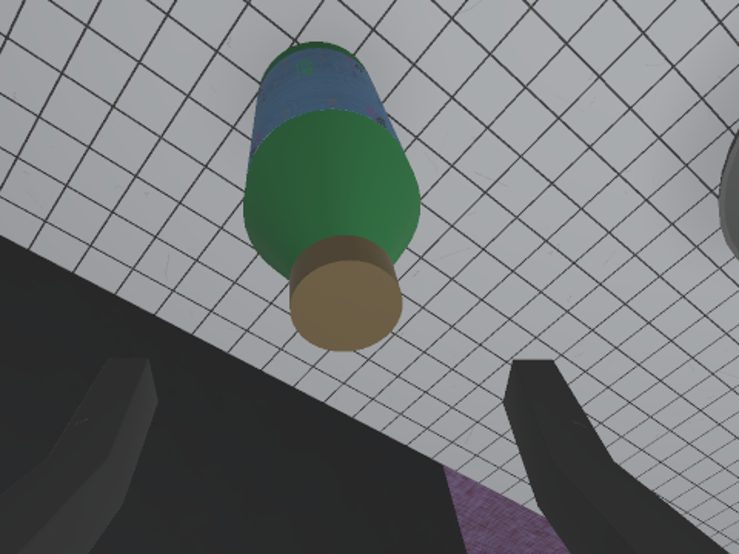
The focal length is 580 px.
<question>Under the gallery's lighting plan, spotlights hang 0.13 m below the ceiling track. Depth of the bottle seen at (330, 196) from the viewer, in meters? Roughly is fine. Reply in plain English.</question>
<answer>It's roughly 0.17 m from the lens.</answer>
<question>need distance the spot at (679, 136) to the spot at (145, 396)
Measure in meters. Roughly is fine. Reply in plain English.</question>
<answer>They're about 0.33 m apart.</answer>
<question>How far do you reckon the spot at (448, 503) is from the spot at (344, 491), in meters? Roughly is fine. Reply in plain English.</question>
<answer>Looks like 0.27 m.</answer>
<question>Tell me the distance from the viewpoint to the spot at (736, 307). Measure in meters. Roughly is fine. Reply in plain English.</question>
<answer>It's roughly 0.42 m from the lens.</answer>
